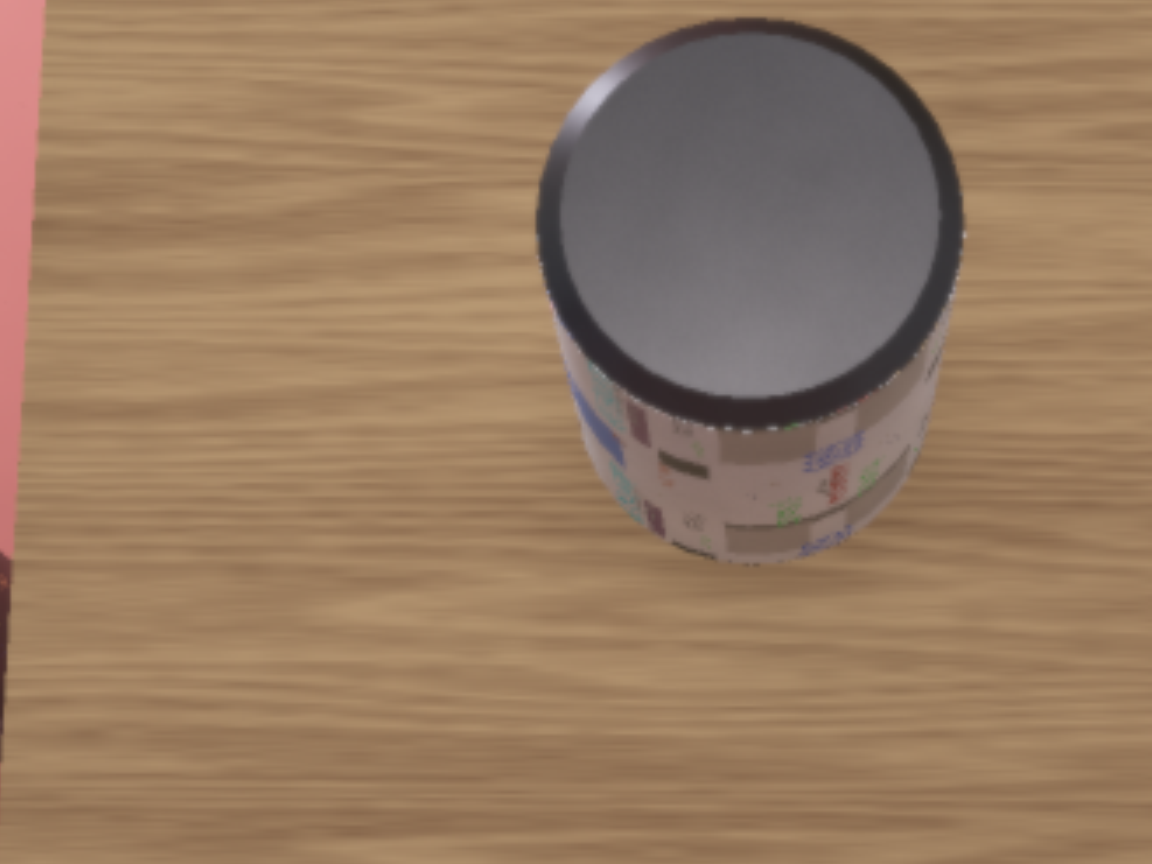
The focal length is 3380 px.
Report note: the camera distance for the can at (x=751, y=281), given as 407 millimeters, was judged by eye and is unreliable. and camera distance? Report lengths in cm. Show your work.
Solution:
Physical span ≈ 6.3 cm
Edges: (558, 338), (959, 238)
Apparent span = √((959 - 558)² + (338 - 238)²) = 413 px
Depth = focal length · physical span / apparent span = 3380 · 6.3 / 413 = 51.6 cm
